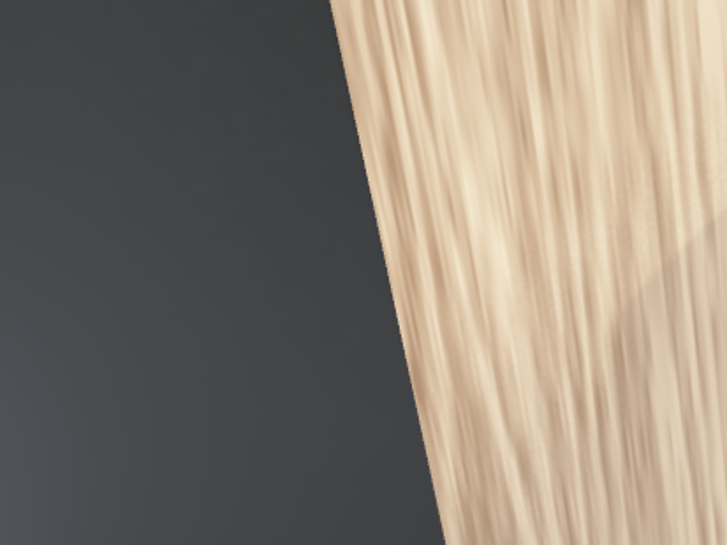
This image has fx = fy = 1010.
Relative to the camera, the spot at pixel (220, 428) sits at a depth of 18.4 cm.
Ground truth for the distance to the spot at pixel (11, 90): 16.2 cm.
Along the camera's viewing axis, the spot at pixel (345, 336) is 17.5 cm out.
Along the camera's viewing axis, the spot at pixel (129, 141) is 16.4 cm out.
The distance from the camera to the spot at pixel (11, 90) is 16.2 cm.
